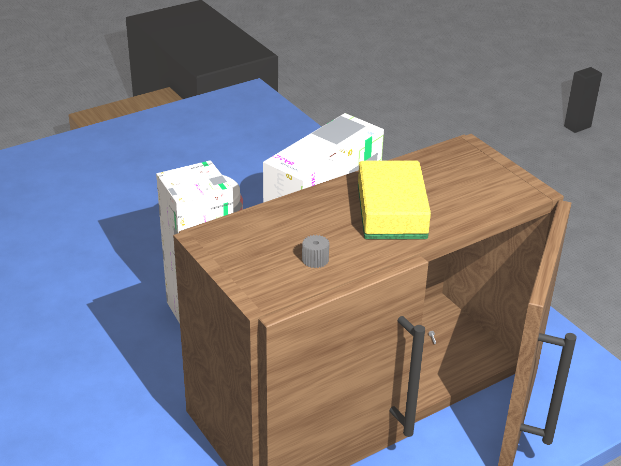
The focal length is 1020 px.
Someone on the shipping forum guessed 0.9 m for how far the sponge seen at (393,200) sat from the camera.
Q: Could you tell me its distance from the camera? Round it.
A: It's roughly 1.03 m from the lens.
